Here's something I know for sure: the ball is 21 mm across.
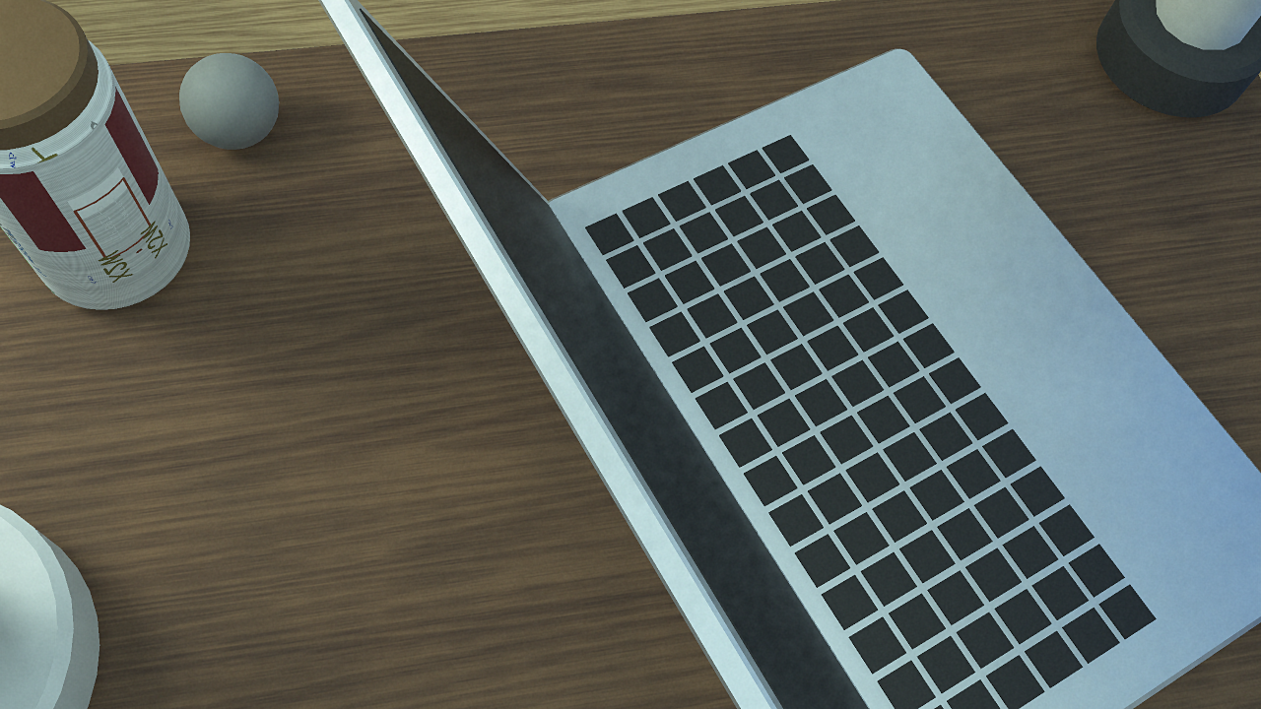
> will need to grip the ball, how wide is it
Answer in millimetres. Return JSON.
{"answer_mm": 21}
